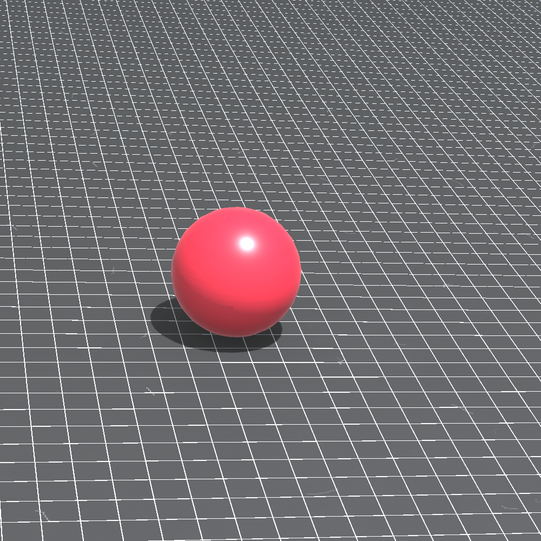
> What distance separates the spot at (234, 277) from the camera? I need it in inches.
roughly 27.4in
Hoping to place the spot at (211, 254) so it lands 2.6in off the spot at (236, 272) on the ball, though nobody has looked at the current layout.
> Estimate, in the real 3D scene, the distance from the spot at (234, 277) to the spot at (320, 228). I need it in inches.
roughly 6.7in
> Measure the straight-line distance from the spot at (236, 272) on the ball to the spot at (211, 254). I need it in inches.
roughly 0.5in
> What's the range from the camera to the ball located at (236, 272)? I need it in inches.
roughly 27.4in
